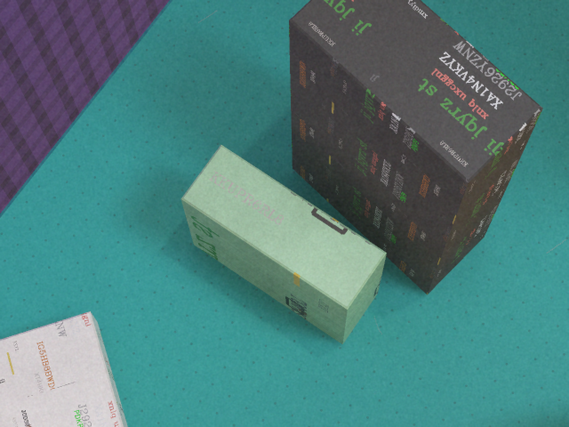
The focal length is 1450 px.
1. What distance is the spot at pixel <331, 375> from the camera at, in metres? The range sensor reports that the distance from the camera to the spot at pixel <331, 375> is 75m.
About 0.651m, going by the photo. Is 75m a typo?
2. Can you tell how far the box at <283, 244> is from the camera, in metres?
0.59m
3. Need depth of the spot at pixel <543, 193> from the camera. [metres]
0.673m
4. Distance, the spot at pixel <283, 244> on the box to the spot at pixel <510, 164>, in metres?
0.101m
